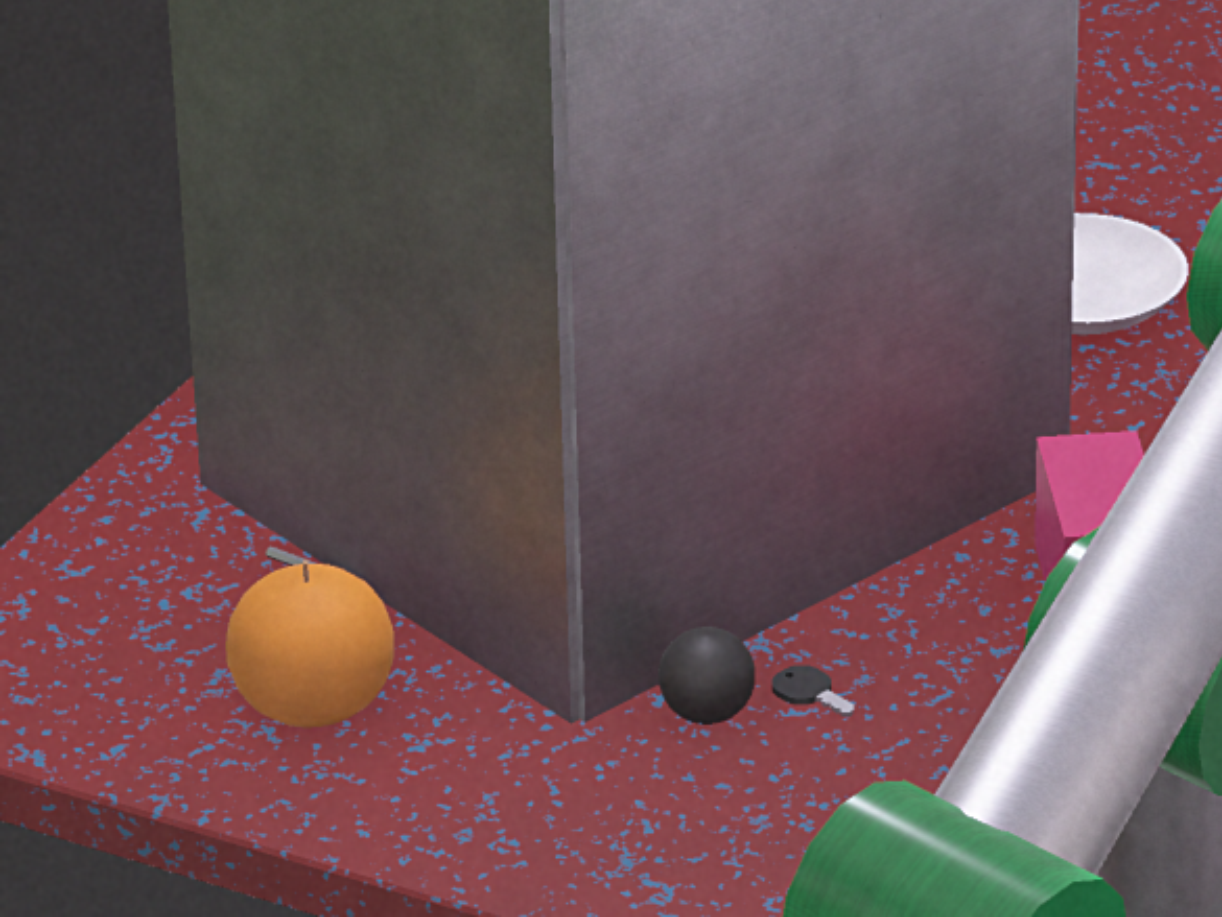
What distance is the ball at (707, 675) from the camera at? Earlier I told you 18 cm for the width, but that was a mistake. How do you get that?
True size ≈ 4.3 cm
Opposite edges: (659, 675), (755, 675)
Size in the image = 755 - 659 = 96 px
Focal length ≈ 5970 px
Distance = focal length * true size / size in the image = 5970 * 4.3 / 96 = 267.4 cm
